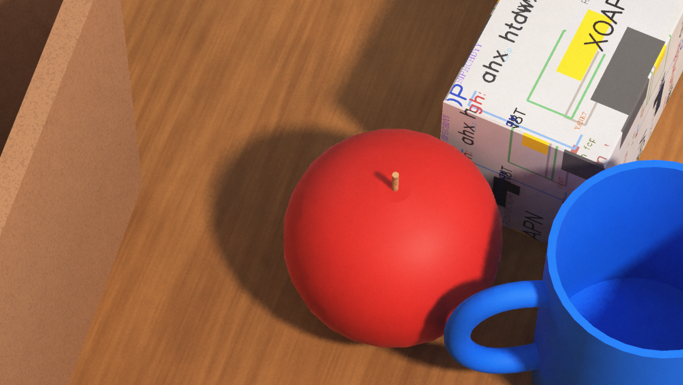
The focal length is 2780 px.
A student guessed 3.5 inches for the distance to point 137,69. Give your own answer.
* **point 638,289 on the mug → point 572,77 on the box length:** 3.7 inches
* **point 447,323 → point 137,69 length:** 7.8 inches
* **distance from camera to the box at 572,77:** 41.6 inches
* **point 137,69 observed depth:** 45.1 inches
